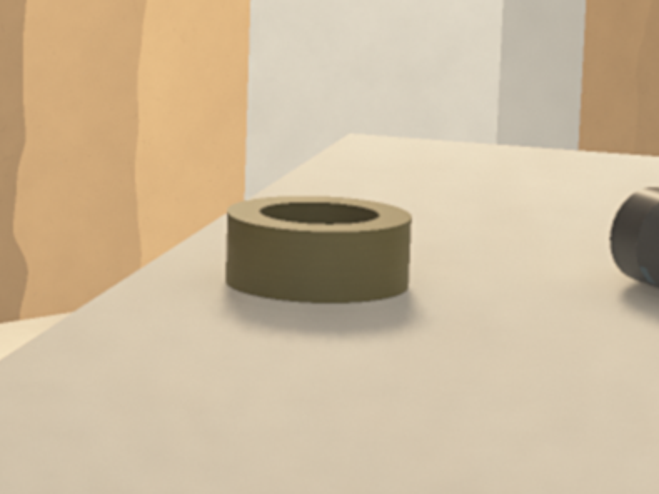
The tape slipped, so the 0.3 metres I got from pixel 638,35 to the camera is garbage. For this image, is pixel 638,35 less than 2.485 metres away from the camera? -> No
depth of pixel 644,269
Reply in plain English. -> I'd estimate 0.816 metres.
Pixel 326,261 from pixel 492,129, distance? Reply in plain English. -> They're about 1.766 metres apart.
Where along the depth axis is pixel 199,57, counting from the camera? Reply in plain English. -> Looks like 4.03 metres.
